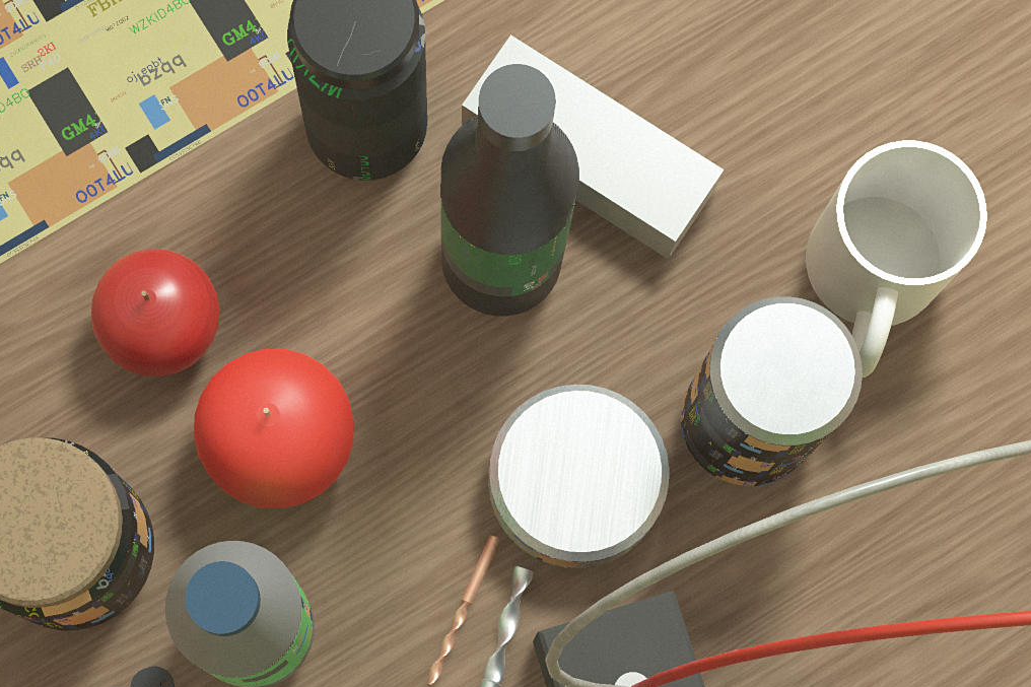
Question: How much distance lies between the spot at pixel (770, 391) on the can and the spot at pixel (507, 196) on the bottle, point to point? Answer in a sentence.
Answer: The vector from the spot at pixel (770, 391) on the can to the spot at pixel (507, 196) on the bottle has a length of 5.6 in.

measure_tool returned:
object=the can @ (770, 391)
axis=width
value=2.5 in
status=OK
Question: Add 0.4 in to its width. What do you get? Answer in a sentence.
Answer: Going by the figure you gave, it's 2.9 in.

